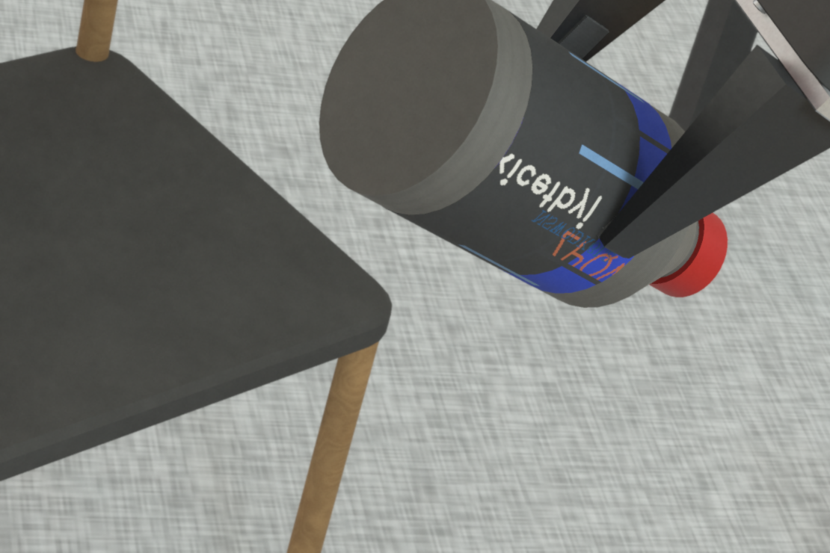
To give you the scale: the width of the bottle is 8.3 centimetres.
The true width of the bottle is 8.3 centimetres.
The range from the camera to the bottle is 81.5 centimetres.
